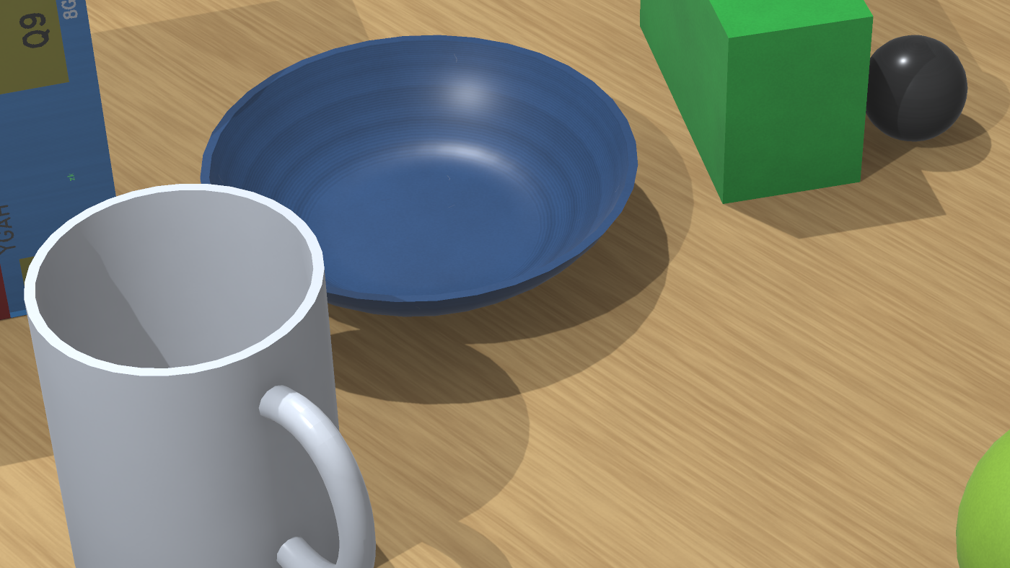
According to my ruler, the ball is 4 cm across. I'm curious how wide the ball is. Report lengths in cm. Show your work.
Actual size ≈ 4.0 cm, as given
No estimate is needed, so the answer is 4.0 cm.
